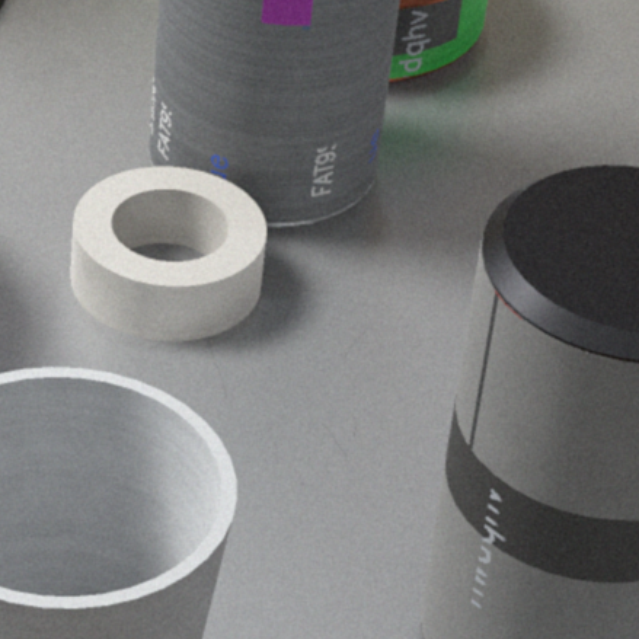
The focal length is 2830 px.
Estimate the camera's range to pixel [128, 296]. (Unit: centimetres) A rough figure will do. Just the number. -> 75
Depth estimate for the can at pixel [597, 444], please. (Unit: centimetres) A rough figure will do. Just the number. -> 60
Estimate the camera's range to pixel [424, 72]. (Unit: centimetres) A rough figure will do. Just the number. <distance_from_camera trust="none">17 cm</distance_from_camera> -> 85
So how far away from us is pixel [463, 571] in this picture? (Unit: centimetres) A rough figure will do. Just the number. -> 64
